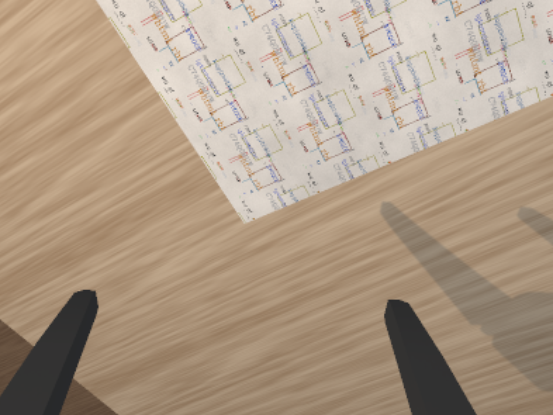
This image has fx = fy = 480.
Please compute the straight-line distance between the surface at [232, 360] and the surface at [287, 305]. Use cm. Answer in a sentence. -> Measured in 3D, the distance from the surface at [232, 360] to the surface at [287, 305] is 9.5 cm.
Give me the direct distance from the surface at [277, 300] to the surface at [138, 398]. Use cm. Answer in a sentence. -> The distance from the surface at [277, 300] to the surface at [138, 398] is 21.4 cm.
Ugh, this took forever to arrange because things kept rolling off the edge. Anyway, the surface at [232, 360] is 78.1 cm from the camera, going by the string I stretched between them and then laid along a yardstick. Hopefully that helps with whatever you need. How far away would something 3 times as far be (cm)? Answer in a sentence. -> Going by the figure you gave, it's 234.3 cm.
